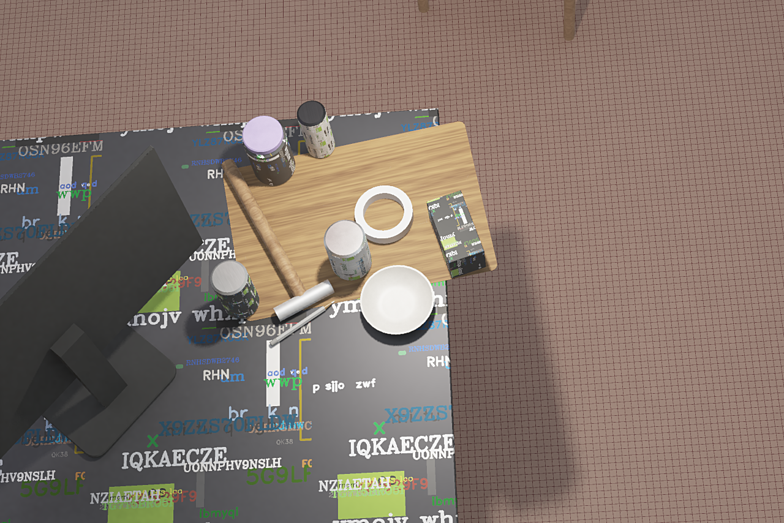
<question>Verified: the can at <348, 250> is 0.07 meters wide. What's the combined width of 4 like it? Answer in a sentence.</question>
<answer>It works out to 0.28 meters.</answer>
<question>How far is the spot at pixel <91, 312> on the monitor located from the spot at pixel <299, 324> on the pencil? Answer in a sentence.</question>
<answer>I get 0.38 meters.</answer>
